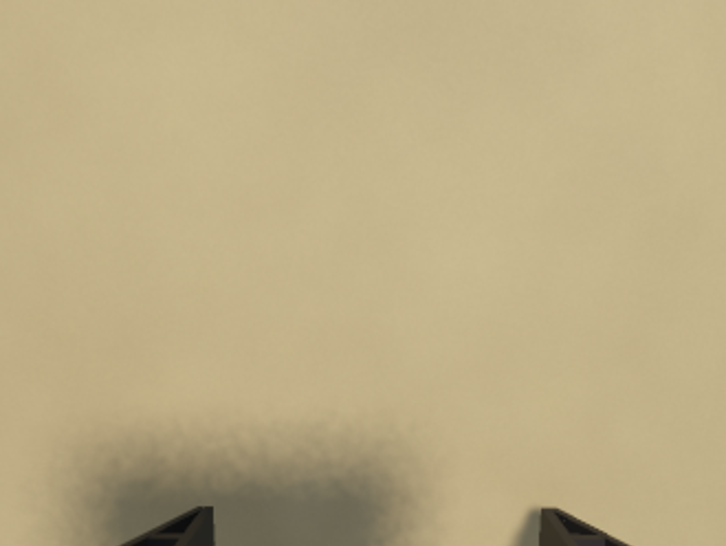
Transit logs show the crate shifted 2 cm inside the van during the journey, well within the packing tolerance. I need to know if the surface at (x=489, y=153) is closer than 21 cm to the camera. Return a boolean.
true

